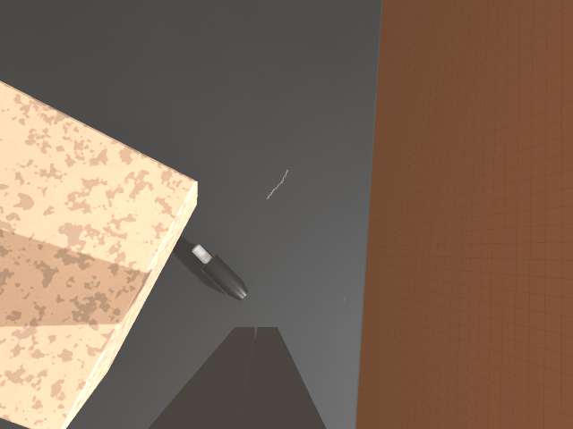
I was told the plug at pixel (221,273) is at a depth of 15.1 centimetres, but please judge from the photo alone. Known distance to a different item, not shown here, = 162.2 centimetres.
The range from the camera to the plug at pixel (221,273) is 19.9 centimetres.
